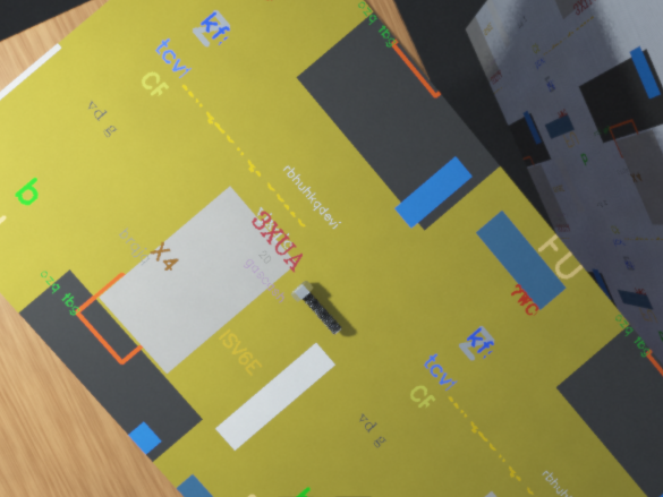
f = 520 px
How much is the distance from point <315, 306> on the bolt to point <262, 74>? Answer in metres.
0.196 m
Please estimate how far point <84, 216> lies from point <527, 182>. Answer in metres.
0.953 m
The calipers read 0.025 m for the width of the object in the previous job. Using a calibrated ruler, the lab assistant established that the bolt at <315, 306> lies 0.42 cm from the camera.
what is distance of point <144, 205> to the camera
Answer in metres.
0.425 m
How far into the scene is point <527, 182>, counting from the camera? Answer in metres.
1.129 m
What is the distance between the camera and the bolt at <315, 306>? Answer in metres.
That 0.42 cm doesn't fit this picture. I'd estimate 0.42 m.
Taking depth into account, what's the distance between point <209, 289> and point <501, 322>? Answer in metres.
0.248 m
